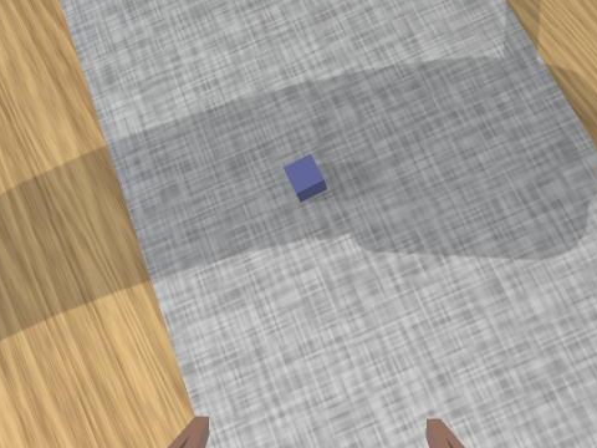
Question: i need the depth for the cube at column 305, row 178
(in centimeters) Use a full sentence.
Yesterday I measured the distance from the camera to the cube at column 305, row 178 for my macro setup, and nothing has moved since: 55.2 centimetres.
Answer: The z-distance from the camera to the cube at column 305, row 178 is 55.2 centimetres.

